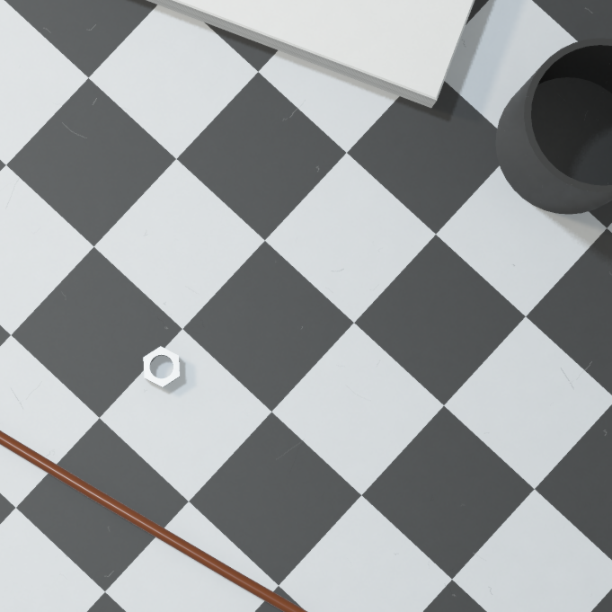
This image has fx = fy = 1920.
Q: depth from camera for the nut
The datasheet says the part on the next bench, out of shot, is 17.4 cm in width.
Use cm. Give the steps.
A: Real size ≈ 1.6 cm
Endpoints: (144, 366), (179, 366)
Size in the image = 179 - 144 = 35 px
Distance = focal length · real size / size in the image = 1920 · 1.6 / 35 = 87.8 cm
